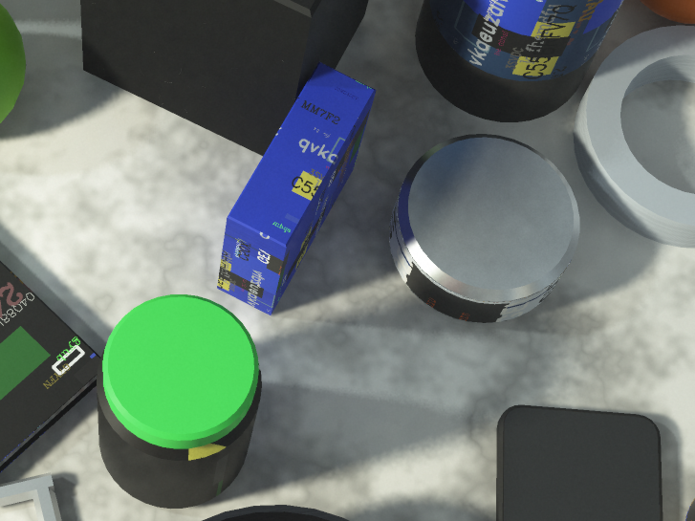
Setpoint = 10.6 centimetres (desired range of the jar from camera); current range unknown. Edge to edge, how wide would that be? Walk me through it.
Depth ≈ 65.0 cm
Endpoints: (97, 401), (259, 401)
Size in pixels = 259 - 97 = 162 px
Focal length ≈ 1640 px
Physical size = depth * size in pixels / focal length = 65.0 * 162 / 1640 = 6.4 cm
